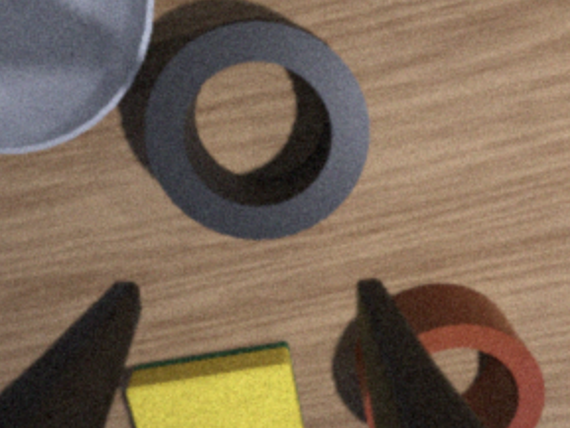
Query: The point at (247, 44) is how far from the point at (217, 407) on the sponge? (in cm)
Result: 23 cm
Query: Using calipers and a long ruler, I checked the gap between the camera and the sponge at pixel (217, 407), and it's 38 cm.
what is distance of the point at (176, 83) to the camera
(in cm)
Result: 28 cm
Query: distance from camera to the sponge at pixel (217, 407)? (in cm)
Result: 38 cm
